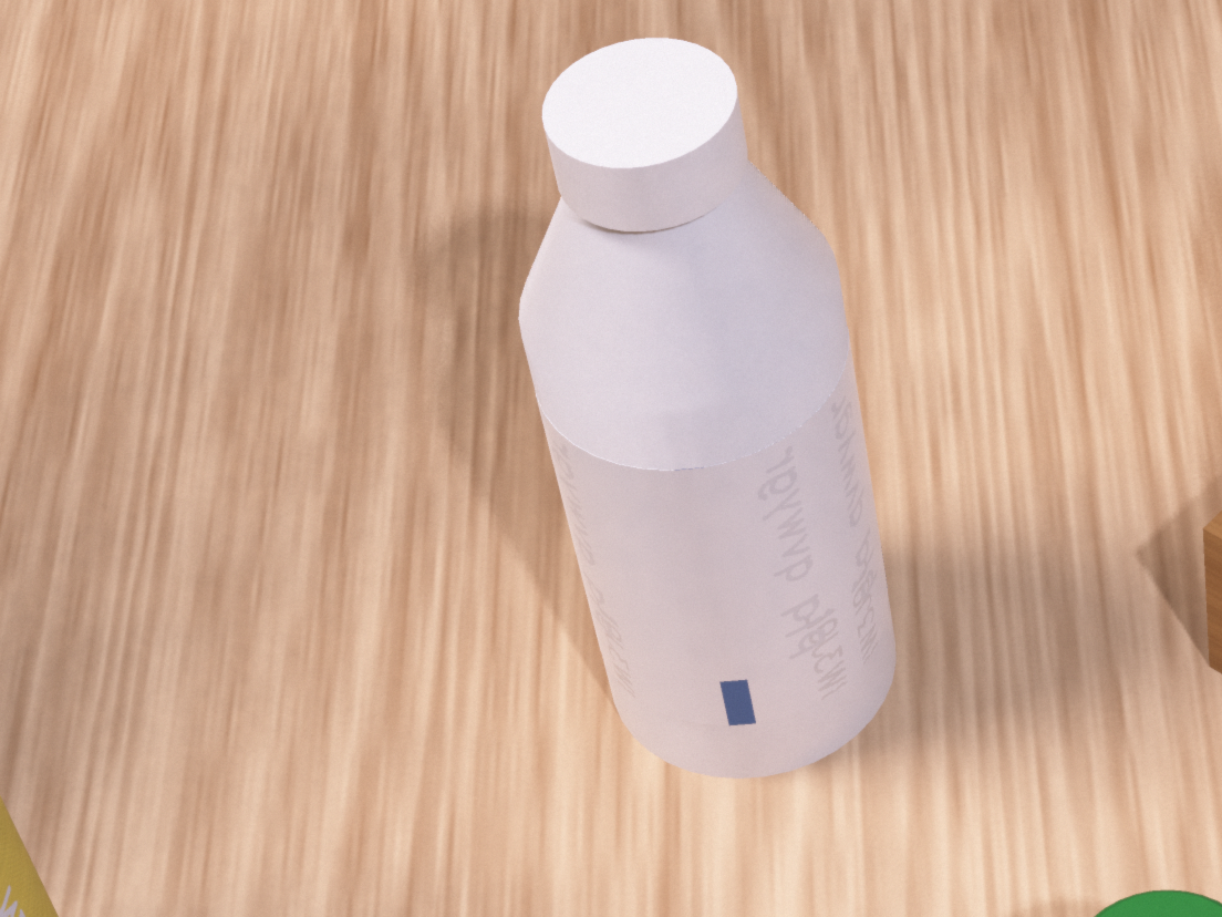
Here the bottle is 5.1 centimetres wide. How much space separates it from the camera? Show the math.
Real size: about 5.1 cm (your figure)
Endpoints: (548, 444), (854, 370)
Size in the image = sqrt((854 - 548)^2 + (444 - 370)^2) = 315 px
Focal length: about 3290 px
Distance from the camera = focal length * real size / size in the image = 3290 * 5.1 / 315 = 53.3 cm
